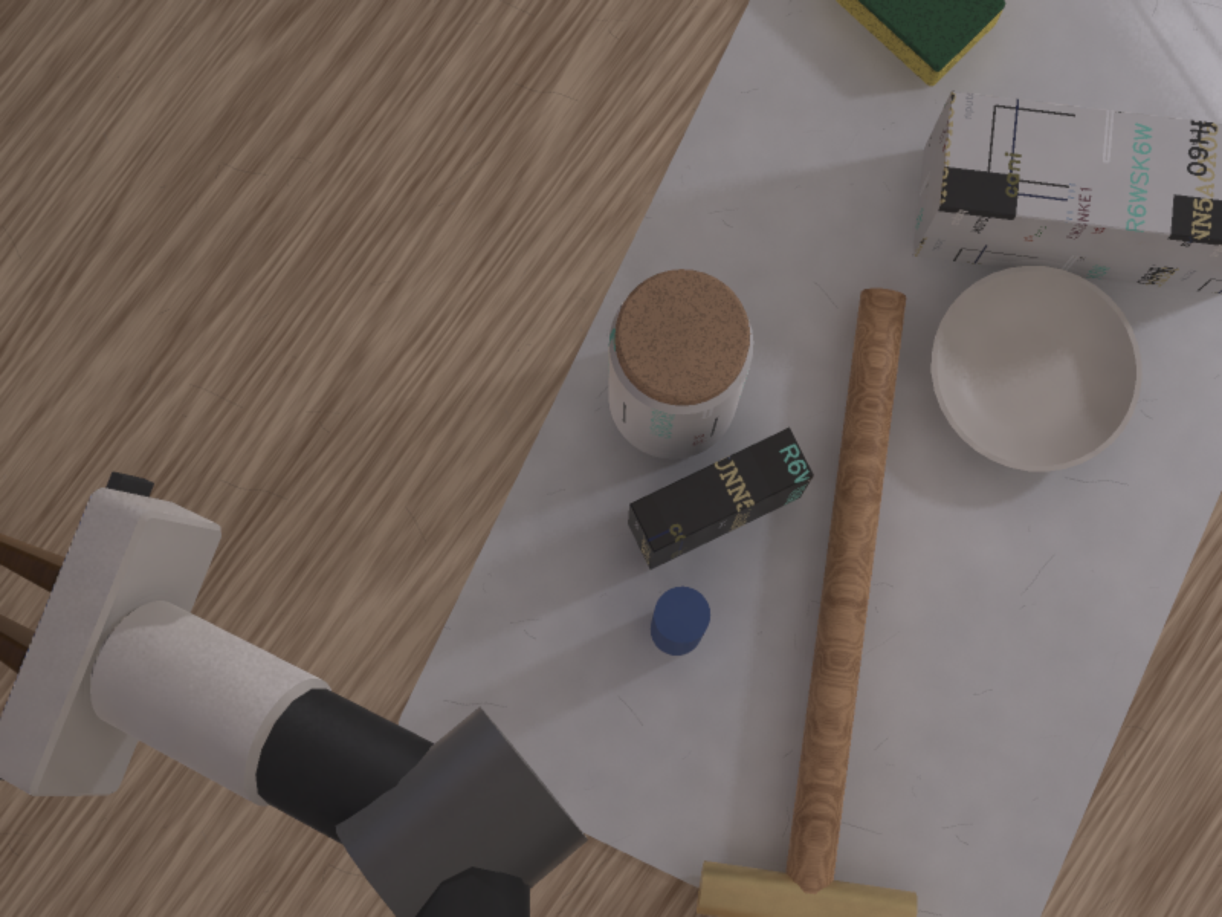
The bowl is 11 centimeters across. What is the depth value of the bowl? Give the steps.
True span = 11.0 cm (your figure)
Edge pixels: (932, 369), (1140, 369)
Span in the image = 1140 - 932 = 208 px
Focal length ~ 2010 px
Distance = focal length * true span / span in the image = 2010 * 11.0 / 208 = 106.3 cm
